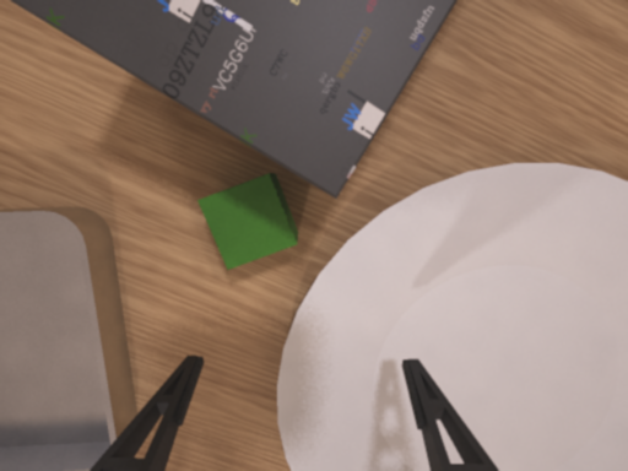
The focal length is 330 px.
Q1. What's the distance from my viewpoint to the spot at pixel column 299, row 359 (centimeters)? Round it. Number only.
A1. 15

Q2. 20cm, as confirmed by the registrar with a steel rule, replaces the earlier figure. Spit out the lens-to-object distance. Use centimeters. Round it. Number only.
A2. 20

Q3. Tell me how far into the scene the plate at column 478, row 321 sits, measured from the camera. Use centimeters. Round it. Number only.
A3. 21

